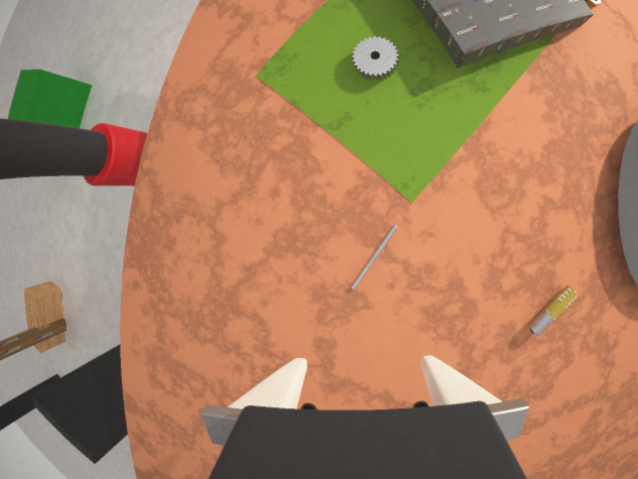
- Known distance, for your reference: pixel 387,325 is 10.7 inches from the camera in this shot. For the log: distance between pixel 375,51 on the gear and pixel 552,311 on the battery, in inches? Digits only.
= 10.8
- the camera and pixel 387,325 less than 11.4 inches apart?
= yes
